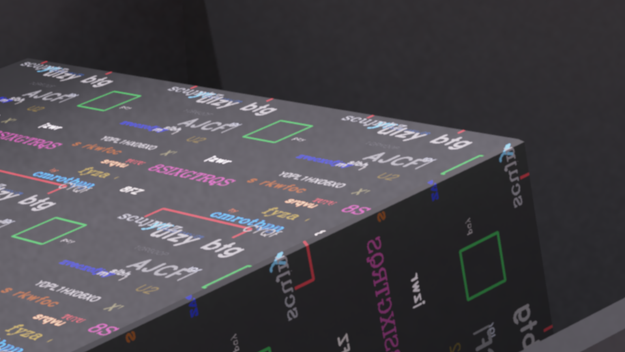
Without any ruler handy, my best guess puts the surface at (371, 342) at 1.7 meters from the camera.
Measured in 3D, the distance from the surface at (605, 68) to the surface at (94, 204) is 0.143 meters.
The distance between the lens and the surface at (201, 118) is 0.562 meters.
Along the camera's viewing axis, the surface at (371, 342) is 0.484 meters out.
